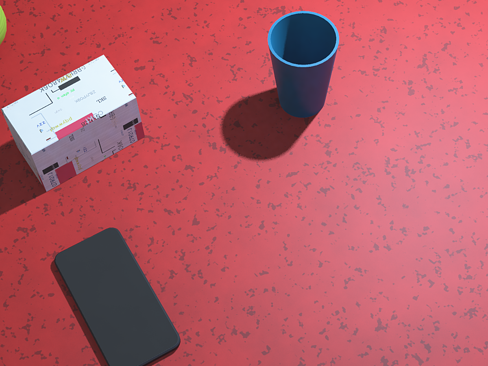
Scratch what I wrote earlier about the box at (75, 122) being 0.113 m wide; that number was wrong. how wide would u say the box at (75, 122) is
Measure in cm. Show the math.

Depth ≈ 108.3 cm
Edge pixels: (21, 152), (130, 90)
Span in the image = sqrt((130 - 21)^2 + (152 - 90)^2) = 125 px
Focal length ≈ 1000 px
True span = depth * span in the image / focal length = 108.3 * 125 / 1000 = 13.5 cm
